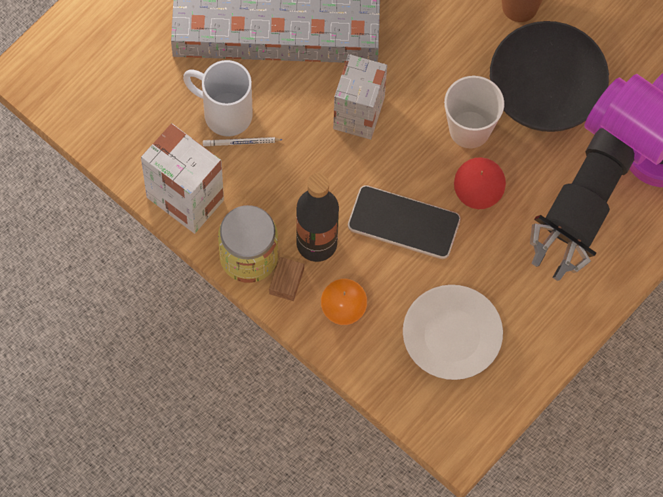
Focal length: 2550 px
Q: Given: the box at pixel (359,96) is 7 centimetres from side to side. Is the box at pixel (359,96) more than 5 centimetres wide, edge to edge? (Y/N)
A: Y
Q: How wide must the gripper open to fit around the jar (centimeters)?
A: 8
